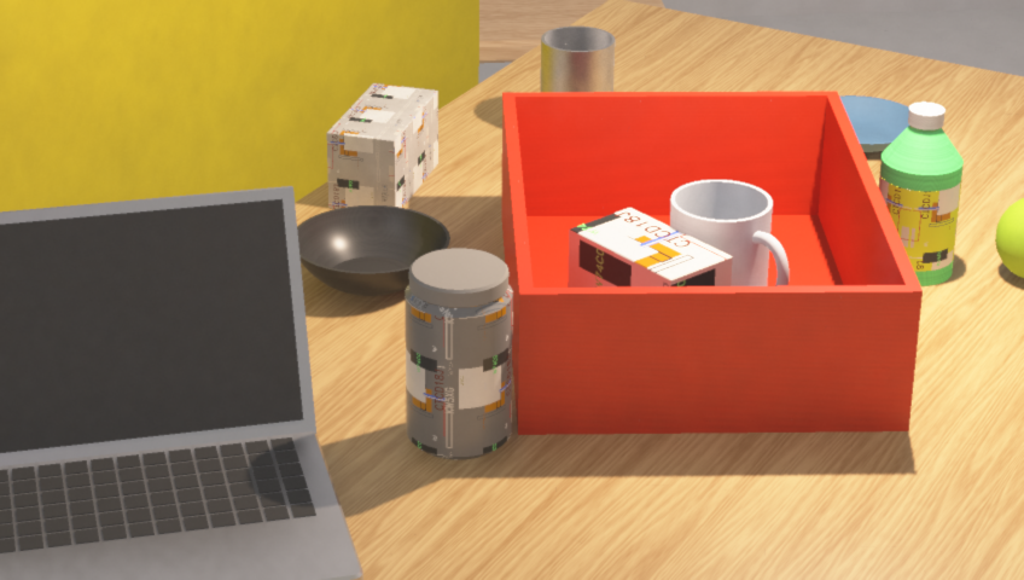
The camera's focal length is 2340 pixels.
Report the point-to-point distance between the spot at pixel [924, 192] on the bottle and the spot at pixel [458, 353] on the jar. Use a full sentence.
A straight line from the spot at pixel [924, 192] on the bottle to the spot at pixel [458, 353] on the jar would be 0.49 meters long.
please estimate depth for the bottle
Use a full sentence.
The bottle is at a depth of 1.98 meters.
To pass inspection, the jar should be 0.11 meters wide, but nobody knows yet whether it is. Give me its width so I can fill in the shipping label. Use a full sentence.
The width across the jar works out to 0.08 meters.
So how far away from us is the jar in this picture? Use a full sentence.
In camera coordinates, the jar has a depth of 1.7 meters.
